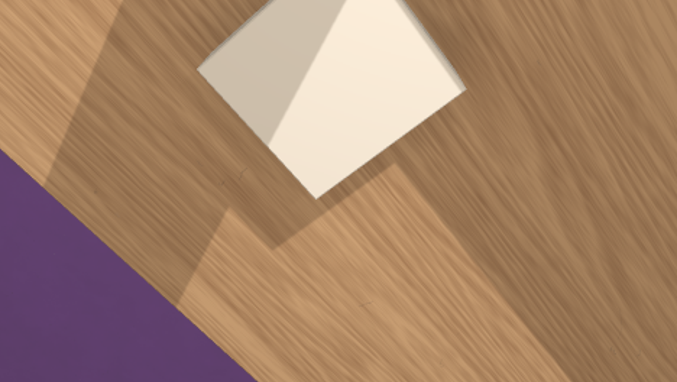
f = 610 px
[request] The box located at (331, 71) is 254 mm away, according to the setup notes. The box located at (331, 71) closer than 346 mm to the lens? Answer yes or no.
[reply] Yes
